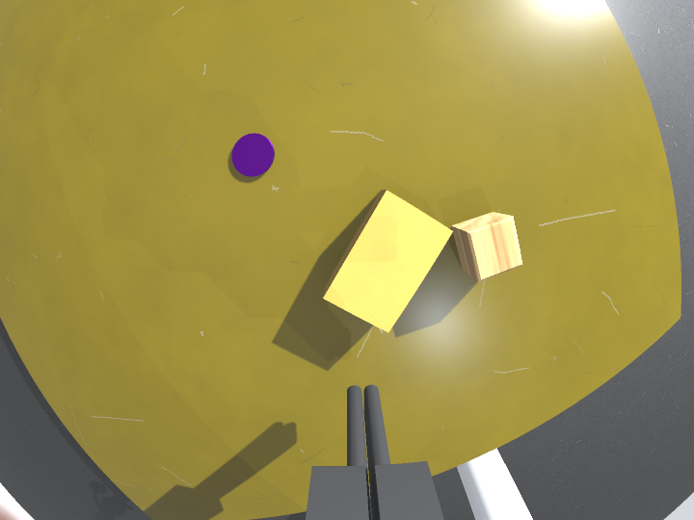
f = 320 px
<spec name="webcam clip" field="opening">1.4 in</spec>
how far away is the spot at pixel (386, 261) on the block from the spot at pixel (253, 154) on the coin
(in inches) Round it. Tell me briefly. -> Looks like 3 in.
